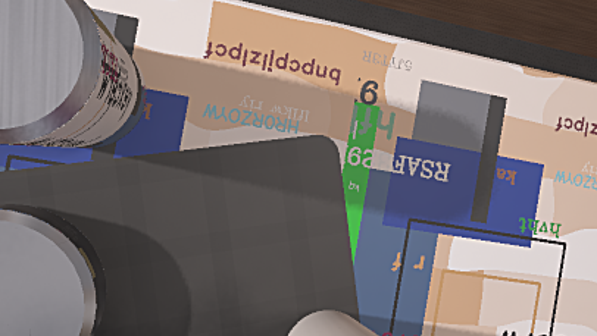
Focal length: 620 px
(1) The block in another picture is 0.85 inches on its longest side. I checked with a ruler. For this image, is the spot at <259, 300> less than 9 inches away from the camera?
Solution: no
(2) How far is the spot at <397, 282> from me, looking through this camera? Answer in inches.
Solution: 13.2 inches
